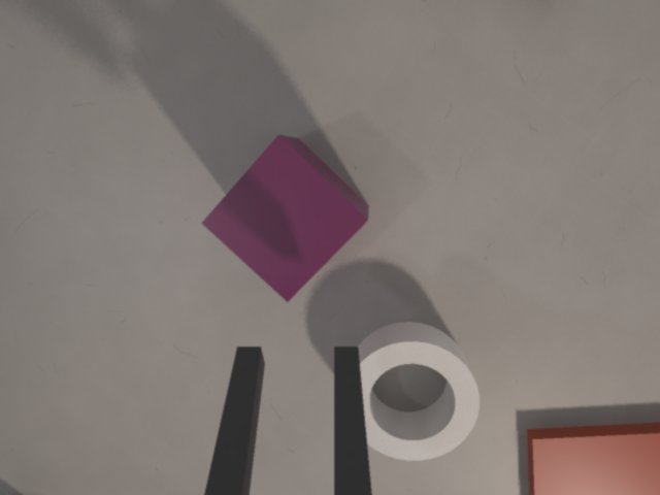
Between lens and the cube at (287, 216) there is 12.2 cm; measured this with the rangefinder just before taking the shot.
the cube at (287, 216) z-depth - 12.2 cm
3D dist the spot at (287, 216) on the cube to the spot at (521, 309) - 9.2 cm
